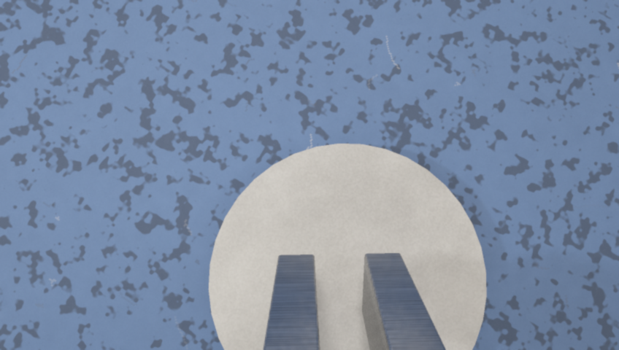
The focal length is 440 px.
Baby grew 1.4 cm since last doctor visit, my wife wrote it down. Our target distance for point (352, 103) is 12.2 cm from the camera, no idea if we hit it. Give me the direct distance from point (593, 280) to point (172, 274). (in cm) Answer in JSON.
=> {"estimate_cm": 13.7}
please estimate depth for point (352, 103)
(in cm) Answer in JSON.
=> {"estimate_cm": 15.2}
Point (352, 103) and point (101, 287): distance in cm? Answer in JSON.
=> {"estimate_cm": 10.2}
